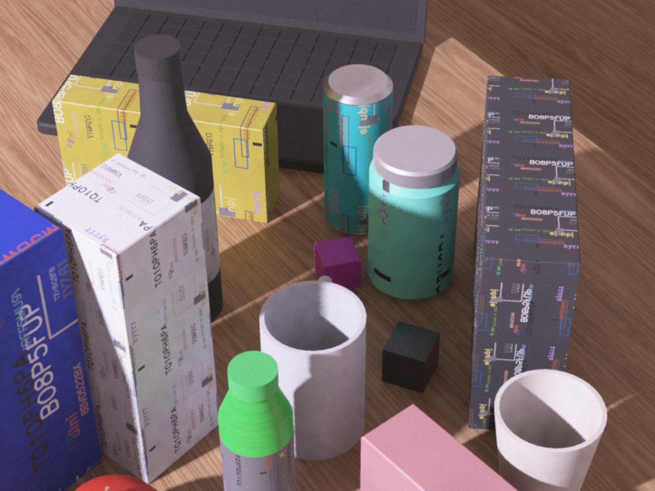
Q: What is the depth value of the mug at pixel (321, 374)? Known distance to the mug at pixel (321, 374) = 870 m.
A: 870 m can't be right. It looks like about 873 mm.
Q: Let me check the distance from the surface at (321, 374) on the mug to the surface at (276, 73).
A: Approximately 460 mm.
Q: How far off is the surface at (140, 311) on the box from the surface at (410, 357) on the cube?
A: Approximately 220 mm.
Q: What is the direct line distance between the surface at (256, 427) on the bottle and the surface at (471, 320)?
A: Approximately 266 mm.
